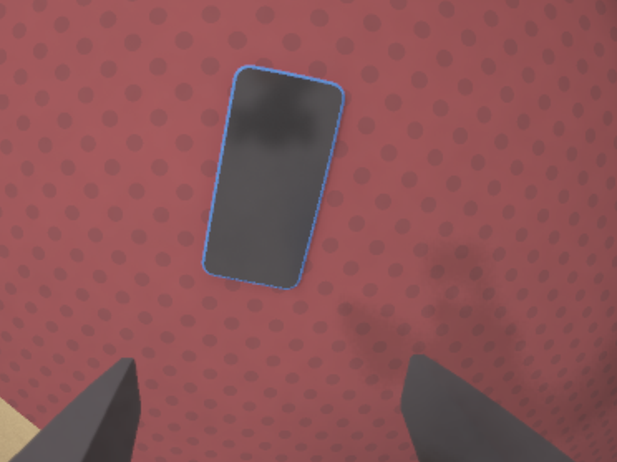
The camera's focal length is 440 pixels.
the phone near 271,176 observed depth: 29.8 cm
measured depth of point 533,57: 29.1 cm
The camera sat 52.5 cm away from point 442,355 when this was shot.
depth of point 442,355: 52.5 cm
